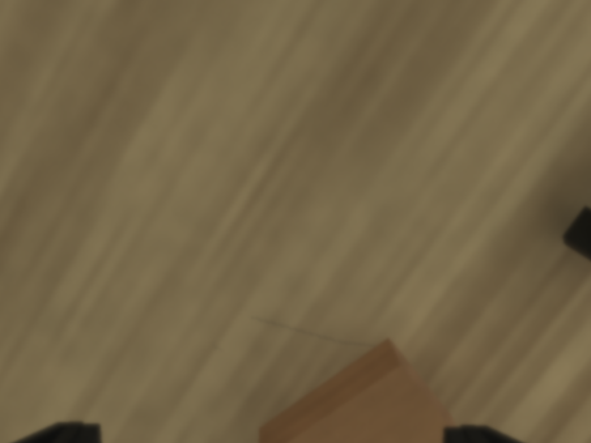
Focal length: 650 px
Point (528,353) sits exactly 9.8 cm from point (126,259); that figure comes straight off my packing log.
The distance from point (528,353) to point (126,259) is 9.8 cm.
